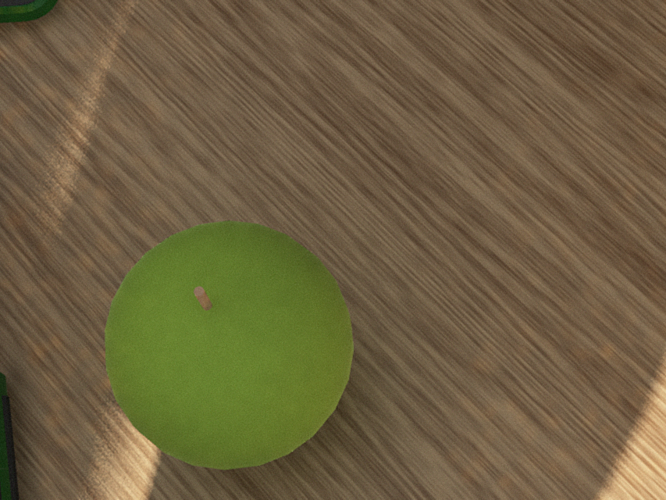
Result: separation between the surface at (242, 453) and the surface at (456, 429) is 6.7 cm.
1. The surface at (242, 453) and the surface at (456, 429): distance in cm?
6.7 cm
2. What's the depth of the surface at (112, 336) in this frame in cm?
33.3 cm
